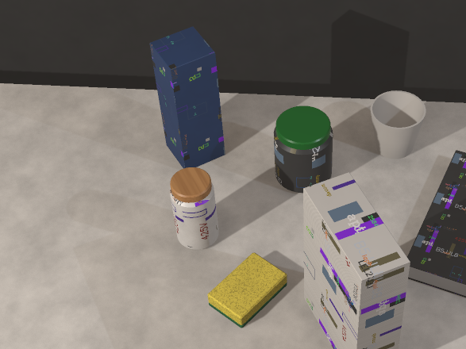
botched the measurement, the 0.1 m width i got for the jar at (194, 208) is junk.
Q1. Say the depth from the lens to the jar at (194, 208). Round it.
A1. roughly 1.36 m

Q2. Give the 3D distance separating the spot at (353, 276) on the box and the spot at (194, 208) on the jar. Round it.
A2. roughly 0.32 m

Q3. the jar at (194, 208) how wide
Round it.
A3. roughly 0.06 m

